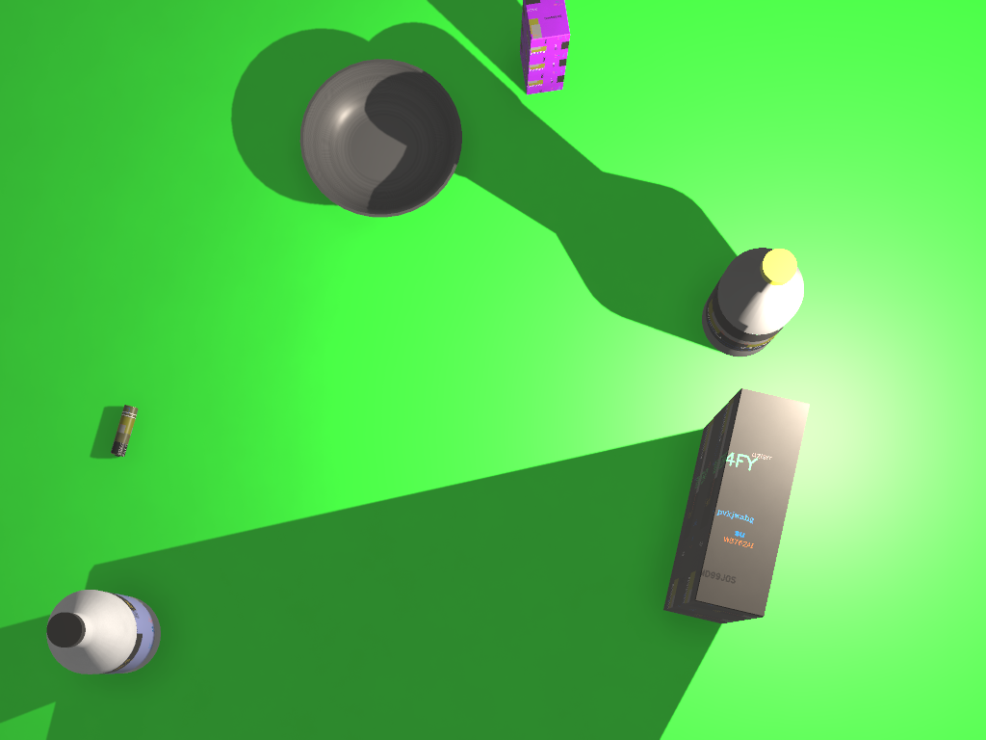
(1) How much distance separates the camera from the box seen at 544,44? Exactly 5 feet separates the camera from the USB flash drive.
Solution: 6.7 feet.
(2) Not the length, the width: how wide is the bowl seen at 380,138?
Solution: 0.5 feet.
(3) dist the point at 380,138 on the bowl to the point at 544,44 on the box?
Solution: 0.8 feet.
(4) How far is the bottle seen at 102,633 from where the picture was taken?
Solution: 6.3 feet.
